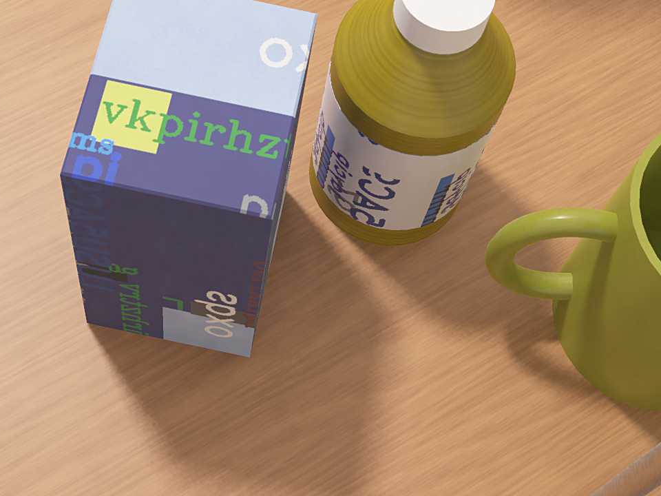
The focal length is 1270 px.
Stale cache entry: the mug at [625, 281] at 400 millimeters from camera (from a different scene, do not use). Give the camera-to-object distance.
421 millimeters
